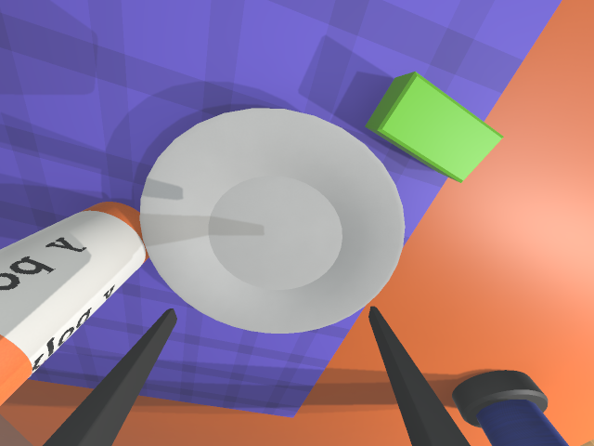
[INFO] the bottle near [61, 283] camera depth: 0.098 m
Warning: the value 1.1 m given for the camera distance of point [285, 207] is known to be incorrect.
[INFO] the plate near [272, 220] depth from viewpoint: 0.149 m
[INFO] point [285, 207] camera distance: 0.144 m
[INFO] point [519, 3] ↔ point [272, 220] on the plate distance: 0.164 m
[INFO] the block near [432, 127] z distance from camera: 0.102 m
